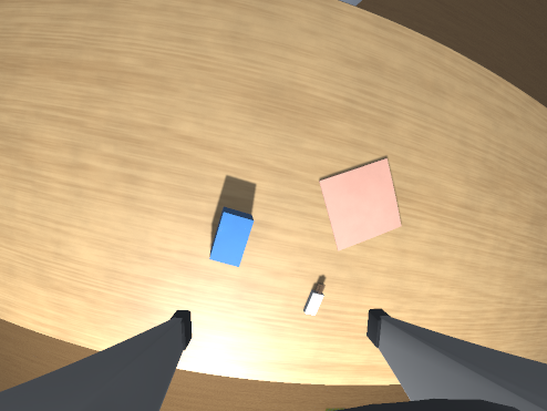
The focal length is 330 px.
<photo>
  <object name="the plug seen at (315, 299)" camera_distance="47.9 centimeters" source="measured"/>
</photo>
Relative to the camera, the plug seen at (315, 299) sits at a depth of 47.9 centimeters.
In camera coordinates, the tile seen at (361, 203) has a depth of 46.8 centimeters.
